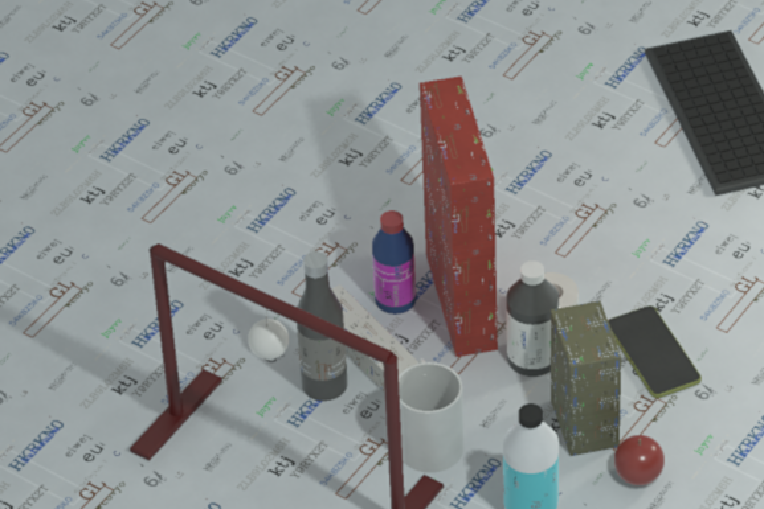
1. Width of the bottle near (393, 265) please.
0.05 meters
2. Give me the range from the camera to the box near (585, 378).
4.19 meters
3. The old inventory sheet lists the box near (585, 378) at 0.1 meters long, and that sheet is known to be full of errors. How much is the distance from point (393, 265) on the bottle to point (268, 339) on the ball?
0.35 meters
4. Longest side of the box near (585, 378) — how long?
0.2 meters
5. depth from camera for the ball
4.09 meters
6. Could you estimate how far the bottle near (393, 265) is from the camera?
4.4 meters
